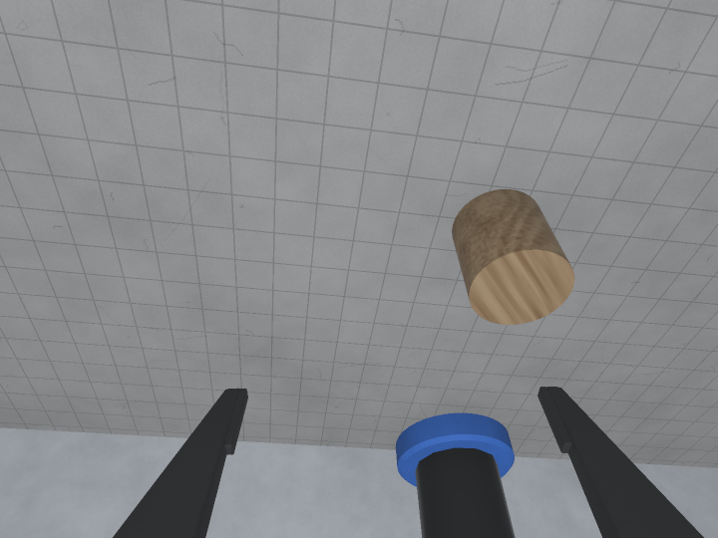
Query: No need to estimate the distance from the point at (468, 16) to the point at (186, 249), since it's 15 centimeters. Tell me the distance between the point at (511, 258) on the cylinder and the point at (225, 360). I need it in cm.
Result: ~17.4 cm
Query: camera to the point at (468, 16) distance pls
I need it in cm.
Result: ~15.4 cm
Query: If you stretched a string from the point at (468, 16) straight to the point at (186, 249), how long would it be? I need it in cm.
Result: 15 cm
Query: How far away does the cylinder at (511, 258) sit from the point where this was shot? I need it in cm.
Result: ~16.9 cm
